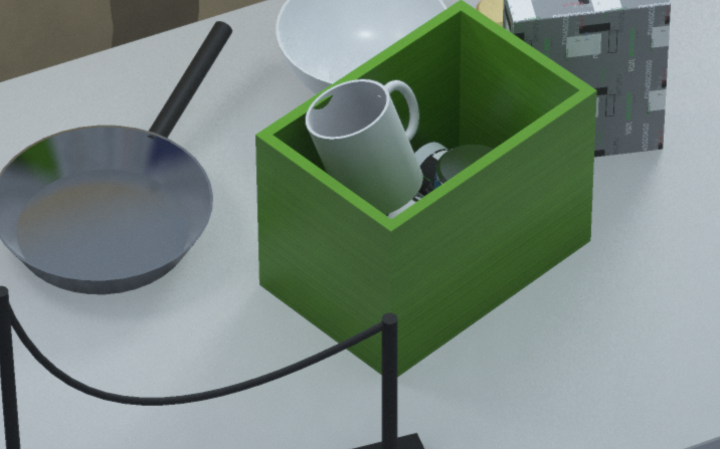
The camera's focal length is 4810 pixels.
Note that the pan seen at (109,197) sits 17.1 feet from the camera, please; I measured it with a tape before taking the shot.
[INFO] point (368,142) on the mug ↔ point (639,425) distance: 1.3 feet
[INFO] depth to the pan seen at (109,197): 17.1 feet
